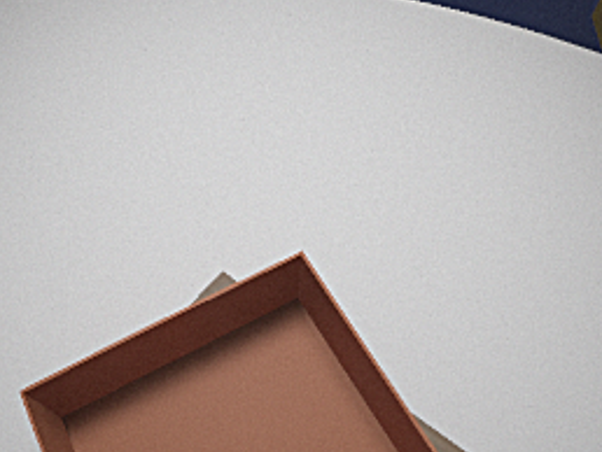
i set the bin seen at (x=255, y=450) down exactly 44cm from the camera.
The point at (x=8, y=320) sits 50cm from the camera.
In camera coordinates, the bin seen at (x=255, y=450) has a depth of 44cm.
